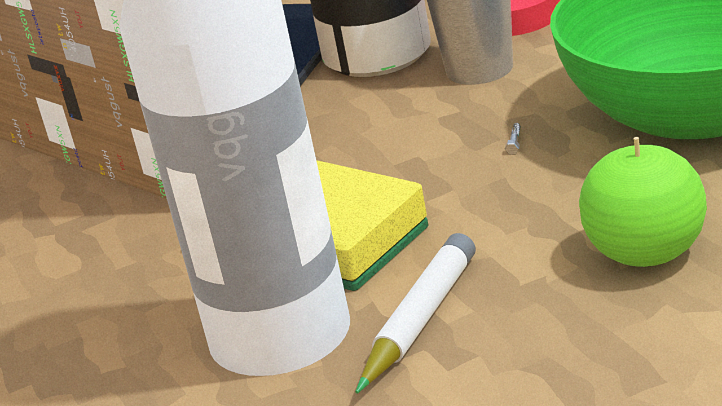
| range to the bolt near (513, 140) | 90 cm |
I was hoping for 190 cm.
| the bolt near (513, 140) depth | 90 cm |
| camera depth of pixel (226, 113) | 68 cm |
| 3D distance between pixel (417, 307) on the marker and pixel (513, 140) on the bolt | 18 cm |
